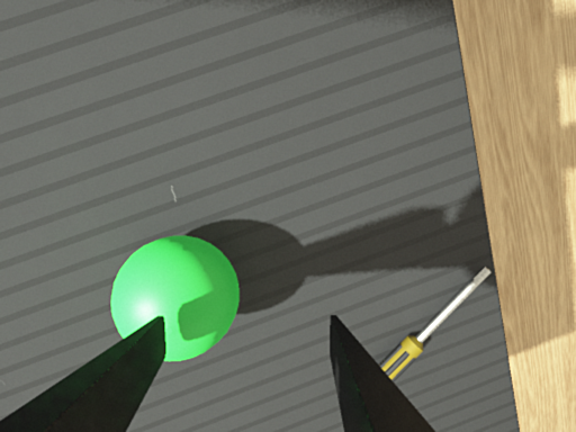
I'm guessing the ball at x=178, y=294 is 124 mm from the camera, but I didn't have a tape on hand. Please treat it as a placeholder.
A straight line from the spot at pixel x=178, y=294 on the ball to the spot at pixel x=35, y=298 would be 102 mm long.
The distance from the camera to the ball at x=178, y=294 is 143 mm.
